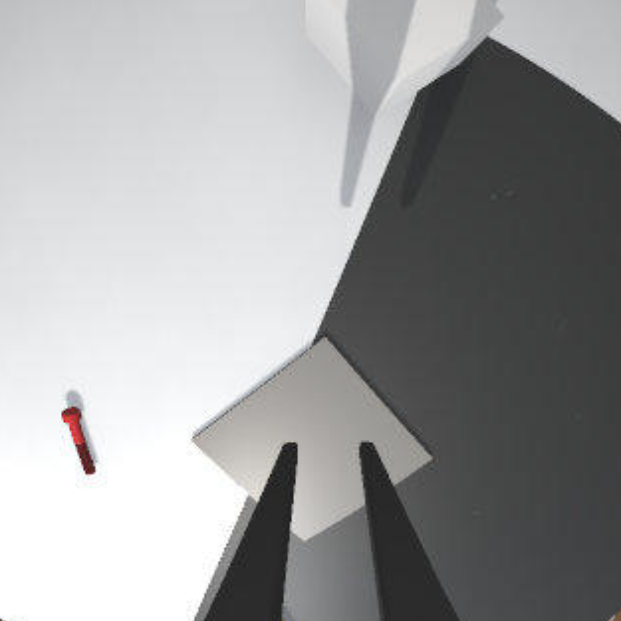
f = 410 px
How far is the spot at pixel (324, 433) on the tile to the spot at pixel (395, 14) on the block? 19.9 centimetres
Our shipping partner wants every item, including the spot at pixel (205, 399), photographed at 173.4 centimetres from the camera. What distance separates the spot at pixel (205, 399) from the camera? 21.5 centimetres
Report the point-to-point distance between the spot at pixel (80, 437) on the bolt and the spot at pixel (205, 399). 8.6 centimetres
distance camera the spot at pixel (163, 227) 19.5 centimetres
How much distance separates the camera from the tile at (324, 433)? 21.4 centimetres
